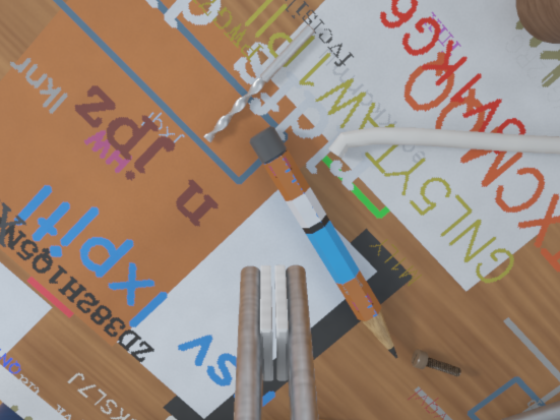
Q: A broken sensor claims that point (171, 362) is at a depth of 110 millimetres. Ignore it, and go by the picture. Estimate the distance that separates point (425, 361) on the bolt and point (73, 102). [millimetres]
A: 172 millimetres.
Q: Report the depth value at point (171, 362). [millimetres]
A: 215 millimetres.
